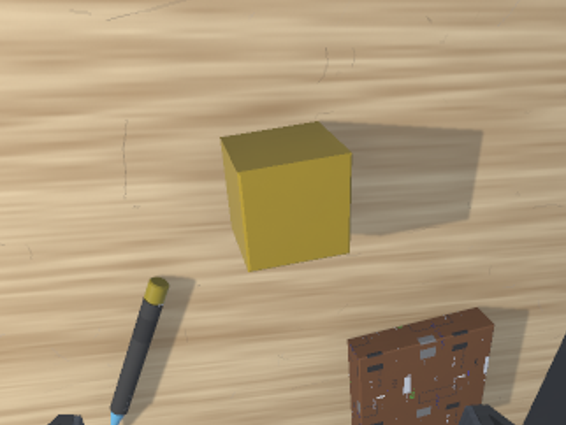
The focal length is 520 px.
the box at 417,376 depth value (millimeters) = 327
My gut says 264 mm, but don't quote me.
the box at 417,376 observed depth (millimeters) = 327
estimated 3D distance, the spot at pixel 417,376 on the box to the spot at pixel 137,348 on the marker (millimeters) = 178
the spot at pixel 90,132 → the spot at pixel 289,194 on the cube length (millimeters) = 95
